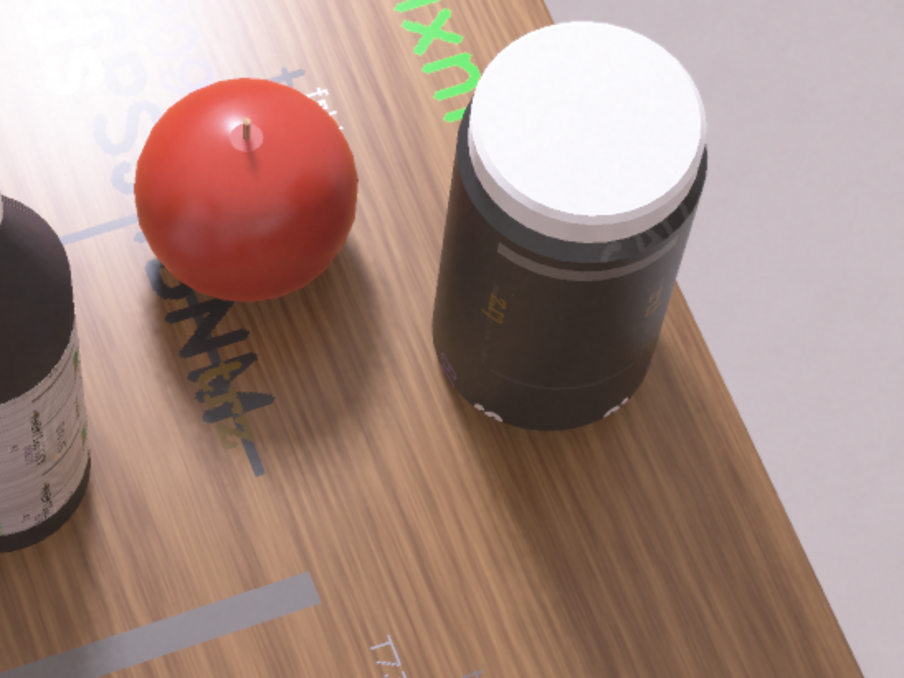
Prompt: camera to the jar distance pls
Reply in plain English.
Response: The range from the camera to the jar is 846 millimetres.

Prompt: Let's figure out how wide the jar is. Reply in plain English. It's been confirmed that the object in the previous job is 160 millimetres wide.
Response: The span of the jar from edge to edge is 73 millimetres.

